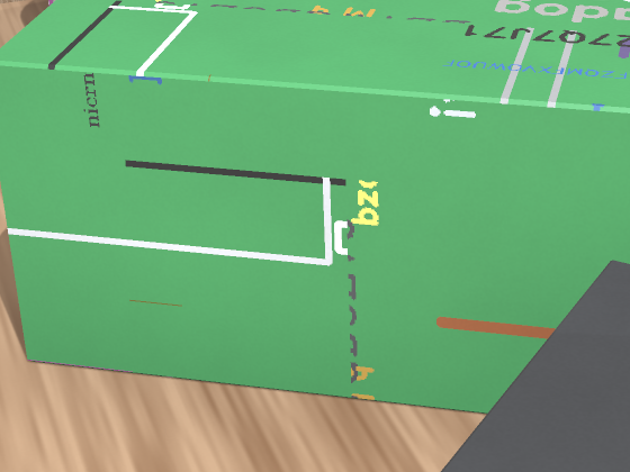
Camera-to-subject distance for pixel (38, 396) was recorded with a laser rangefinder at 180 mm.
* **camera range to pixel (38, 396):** 180 mm.
